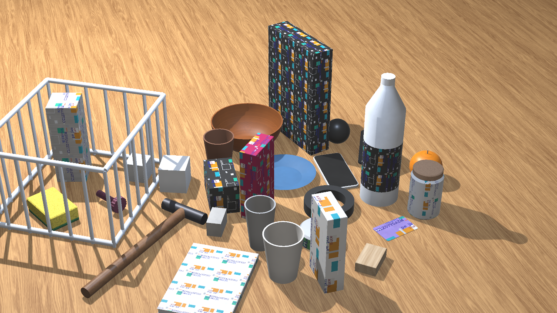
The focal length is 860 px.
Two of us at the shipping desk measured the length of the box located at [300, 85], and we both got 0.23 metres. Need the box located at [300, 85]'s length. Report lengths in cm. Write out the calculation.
True size = 23.0 cm (as stated)
There's nothing to calculate: the length is 23.0 cm.
